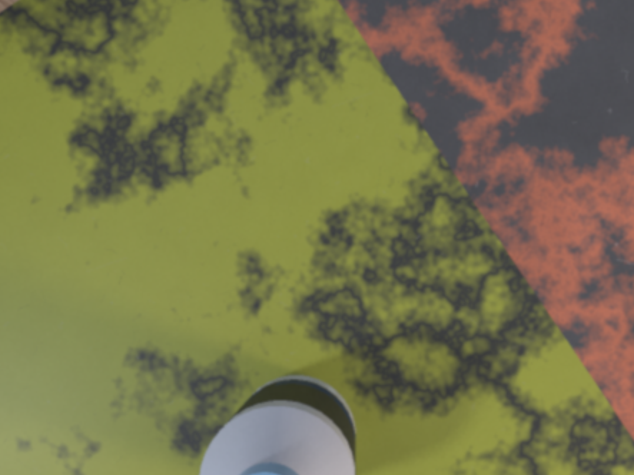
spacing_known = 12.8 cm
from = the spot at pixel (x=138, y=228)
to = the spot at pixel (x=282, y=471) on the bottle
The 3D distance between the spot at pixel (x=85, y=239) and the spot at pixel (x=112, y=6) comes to 8.8 cm.
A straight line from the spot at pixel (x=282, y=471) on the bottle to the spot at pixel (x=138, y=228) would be 12.8 cm long.
